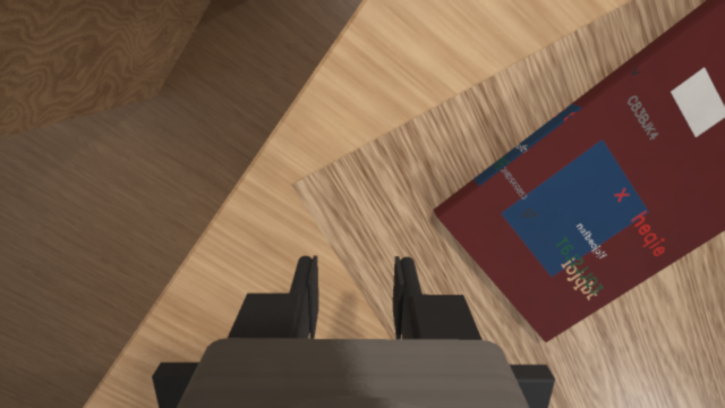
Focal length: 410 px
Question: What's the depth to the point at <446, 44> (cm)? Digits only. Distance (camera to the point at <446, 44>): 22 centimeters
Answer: 22

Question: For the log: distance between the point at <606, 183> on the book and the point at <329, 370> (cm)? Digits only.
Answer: 21.9

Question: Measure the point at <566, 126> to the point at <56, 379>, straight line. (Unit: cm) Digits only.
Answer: 186.6

